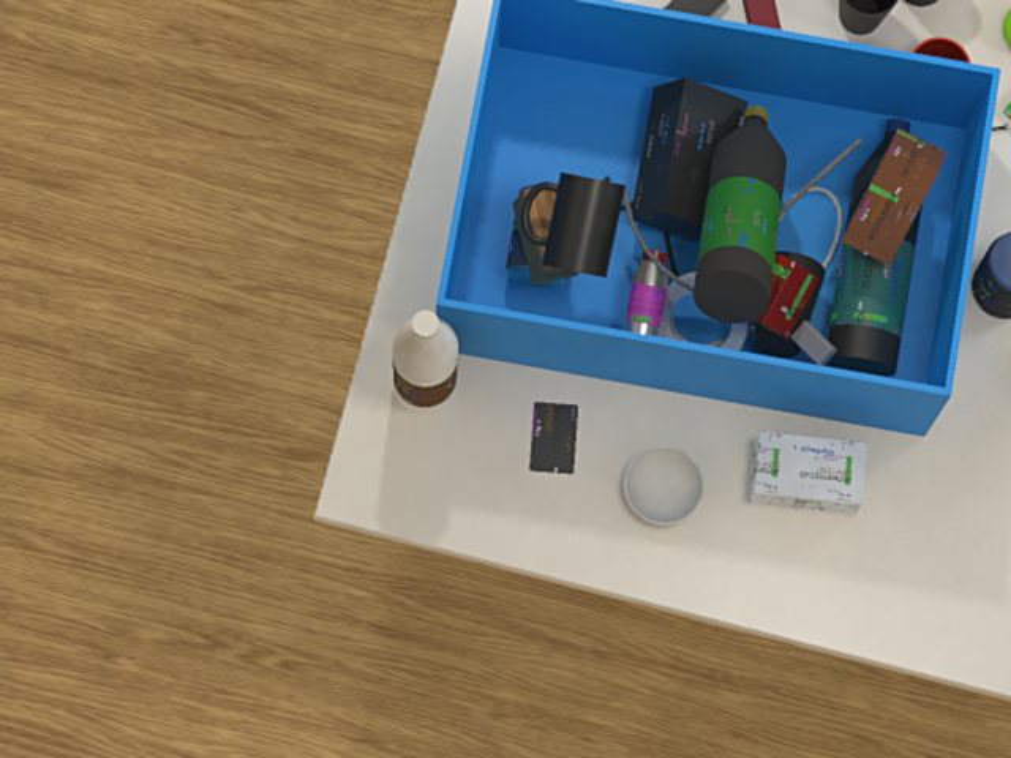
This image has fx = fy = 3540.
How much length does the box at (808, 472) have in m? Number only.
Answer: 0.13
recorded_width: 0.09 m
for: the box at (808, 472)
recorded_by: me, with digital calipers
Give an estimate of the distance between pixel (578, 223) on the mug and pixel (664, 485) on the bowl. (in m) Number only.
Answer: 0.39
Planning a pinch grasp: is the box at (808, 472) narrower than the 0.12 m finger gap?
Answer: yes
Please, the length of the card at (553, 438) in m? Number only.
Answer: 0.09
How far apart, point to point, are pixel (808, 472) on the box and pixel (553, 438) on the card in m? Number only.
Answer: 0.33
